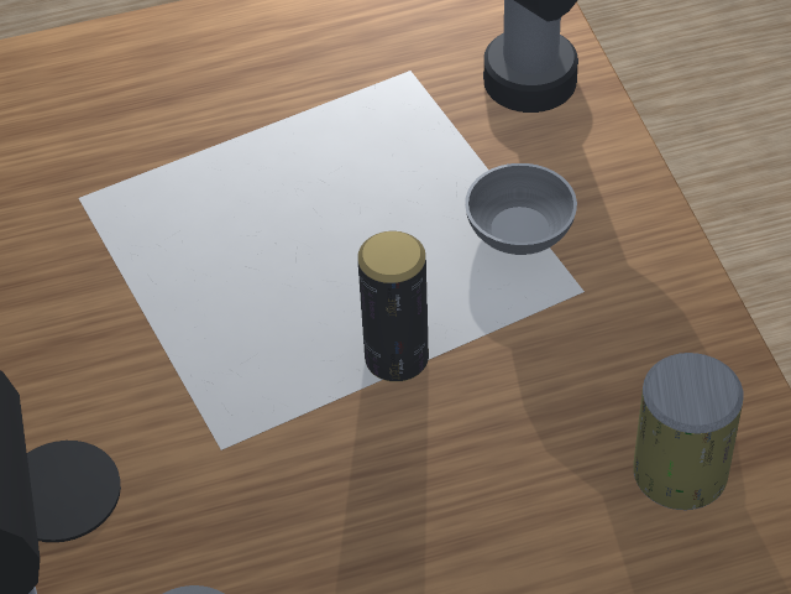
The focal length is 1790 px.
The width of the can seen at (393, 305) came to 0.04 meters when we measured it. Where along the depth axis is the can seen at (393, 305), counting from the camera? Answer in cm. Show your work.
True size ≈ 4.0 cm, as given
Opposite edges: (361, 307), (427, 305)
Apparent size = sqrt((427 - 361)^2 + (307 - 305)^2) = 66 px
Distance from the camera = focal length * true size / apparent size = 1790 * 4.0 / 66 = 108.5 cm
